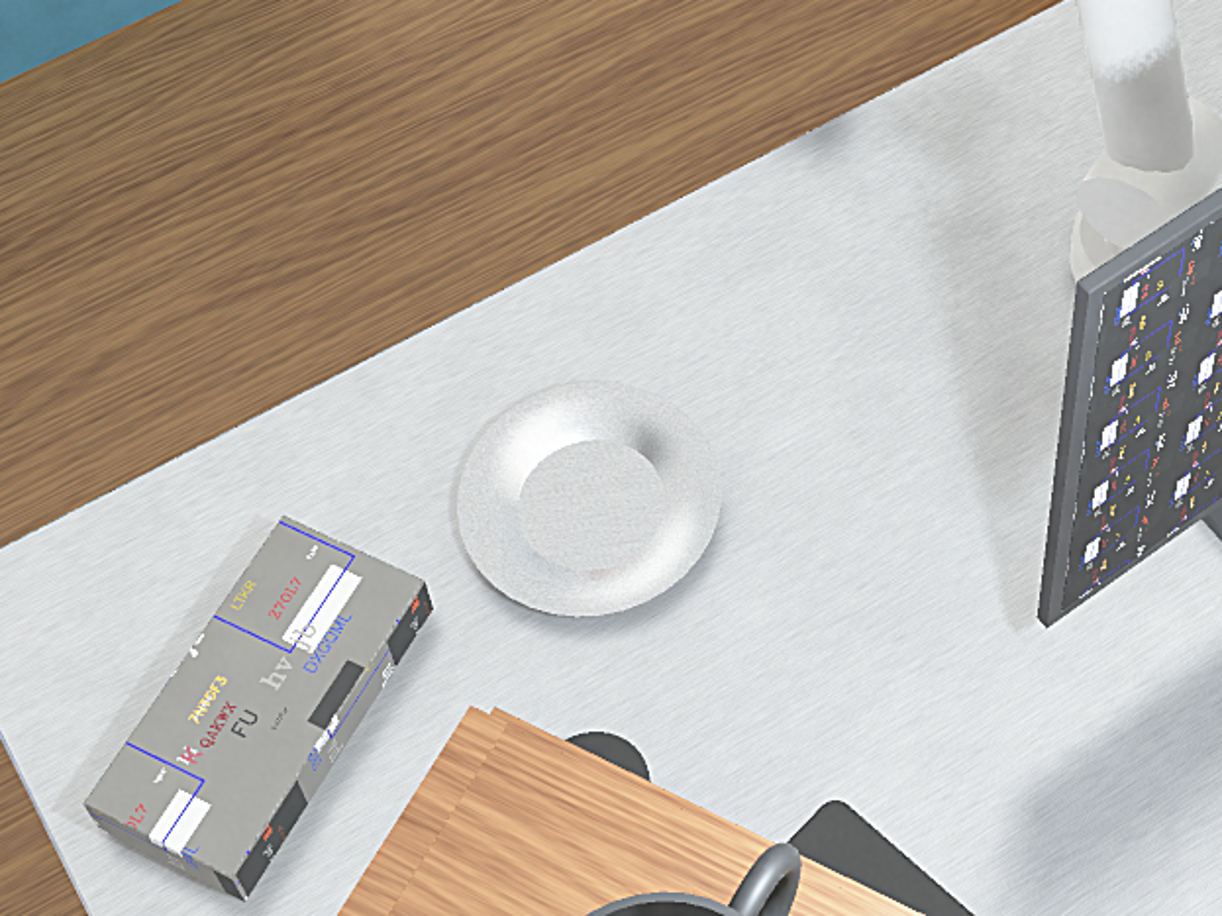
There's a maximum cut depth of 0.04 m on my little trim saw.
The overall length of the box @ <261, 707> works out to 0.19 m.
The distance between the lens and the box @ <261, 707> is 1.44 m.
